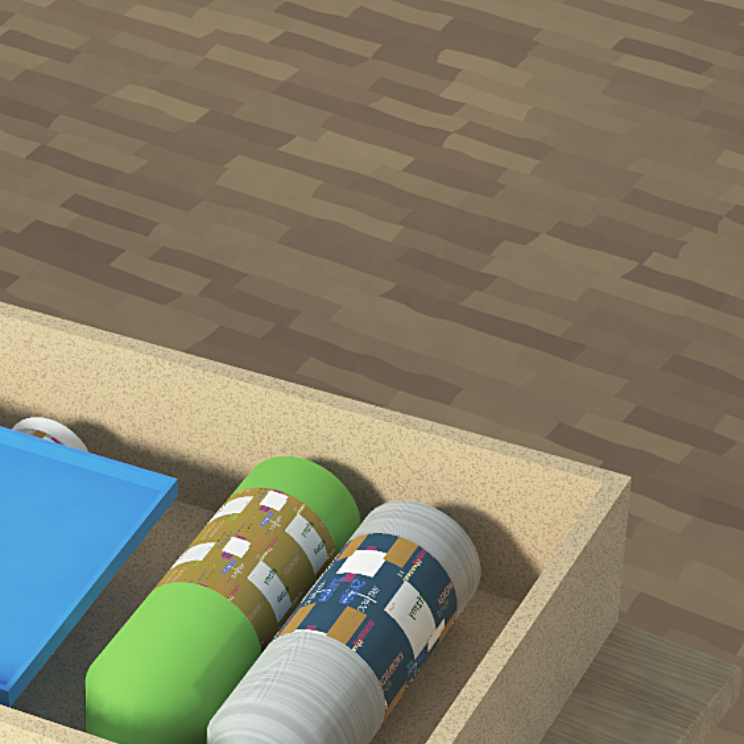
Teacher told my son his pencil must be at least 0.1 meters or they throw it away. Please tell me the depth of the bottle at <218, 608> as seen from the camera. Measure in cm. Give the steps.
Real span ≈ 8.0 cm
Edges: (167, 573), (268, 644)
Span in pixels = √((268 - 167)² + (644 - 573)²) = 123 px
Focal length ≈ 3370 px
Distance from the camera = focal length · real span / span in pixels = 3370 · 8.0 / 123 = 219.2 cm
